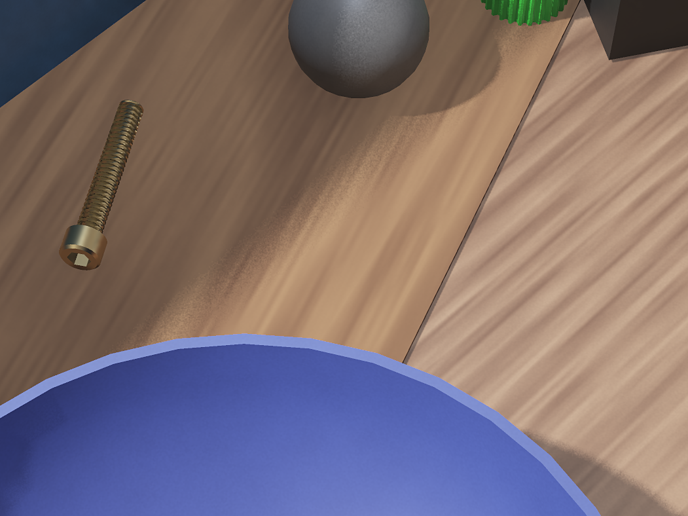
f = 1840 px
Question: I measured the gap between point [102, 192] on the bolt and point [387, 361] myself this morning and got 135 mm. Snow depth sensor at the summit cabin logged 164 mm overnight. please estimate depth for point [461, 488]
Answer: 505 mm.

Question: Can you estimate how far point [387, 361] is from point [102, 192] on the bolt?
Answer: 135 mm.

